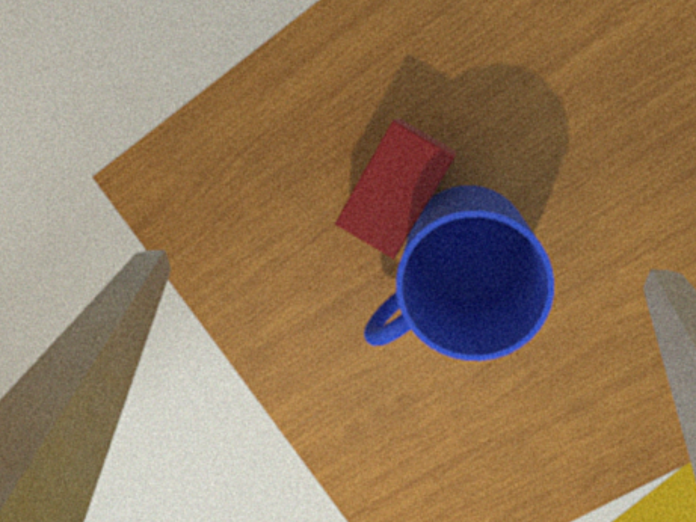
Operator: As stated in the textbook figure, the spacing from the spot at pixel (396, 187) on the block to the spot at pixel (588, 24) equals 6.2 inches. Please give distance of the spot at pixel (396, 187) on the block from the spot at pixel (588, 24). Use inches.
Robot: 6.2 inches
